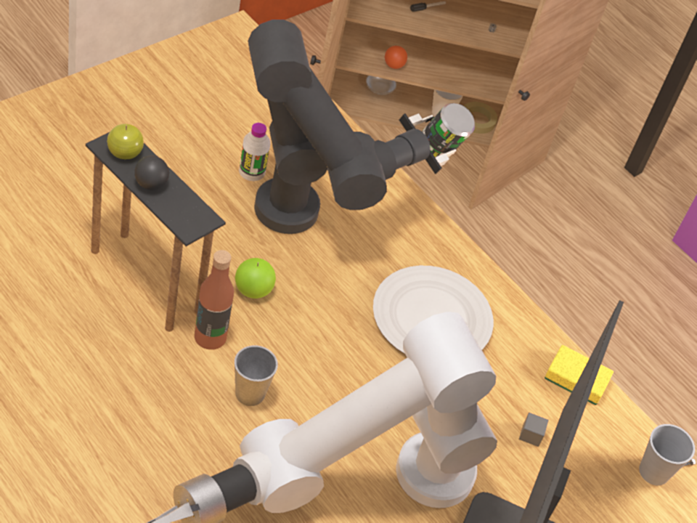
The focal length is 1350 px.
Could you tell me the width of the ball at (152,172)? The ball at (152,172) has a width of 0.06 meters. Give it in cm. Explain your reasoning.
Real size = 6.0 cm (from the question)
There's nothing to calculate: the width is 6.0 cm.
